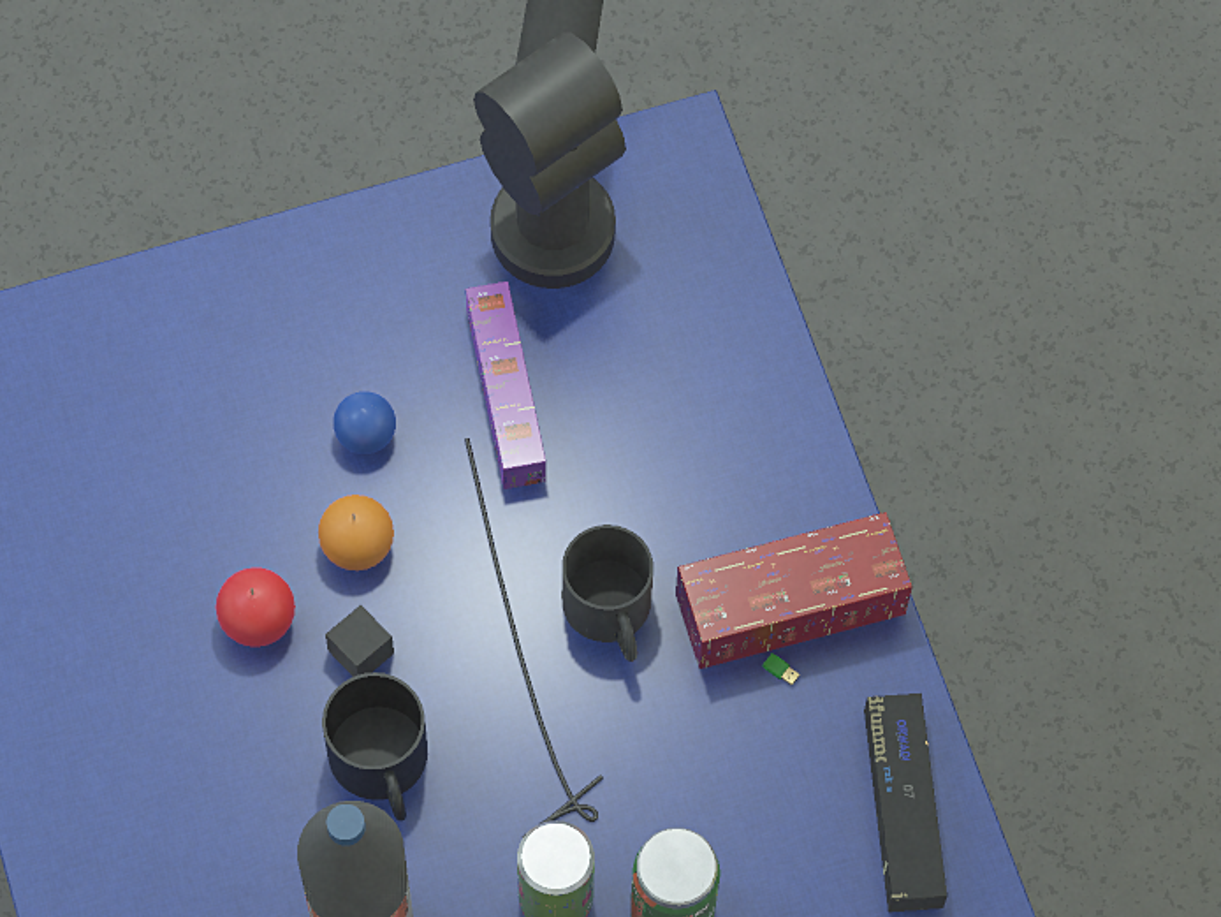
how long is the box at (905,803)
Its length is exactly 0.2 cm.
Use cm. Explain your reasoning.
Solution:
0.2 cm can't be right, so I'll go by the picture.
Distance from the camera ≈ 307.2 cm
Edge pixels: (892, 696), (918, 909)
Size in pixels = √((918 - 892)² + (909 - 696)²) = 215 px
Focal length ≈ 3480 px
Actual size = distance from the camera × size in pixels / focal length = 307.2 × 215 / 3480 = 19.0 cm
